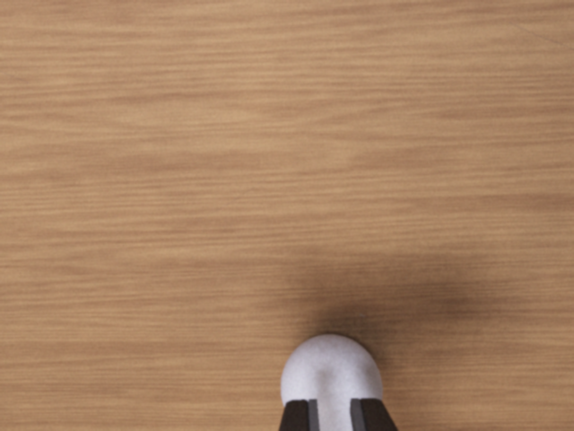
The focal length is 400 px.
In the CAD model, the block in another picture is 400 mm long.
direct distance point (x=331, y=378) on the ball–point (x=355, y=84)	100 mm
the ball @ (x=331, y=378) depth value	142 mm
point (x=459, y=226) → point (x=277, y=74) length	87 mm
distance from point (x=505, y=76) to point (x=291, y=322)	120 mm
